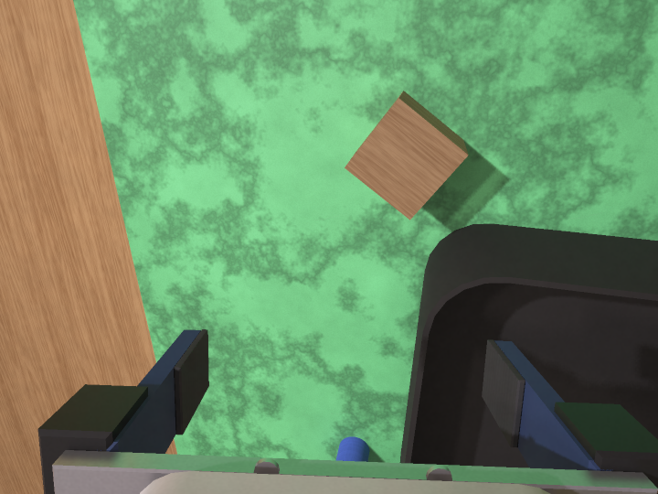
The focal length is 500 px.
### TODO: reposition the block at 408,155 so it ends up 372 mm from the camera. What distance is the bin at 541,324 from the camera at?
372 mm

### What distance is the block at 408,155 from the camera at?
296 mm

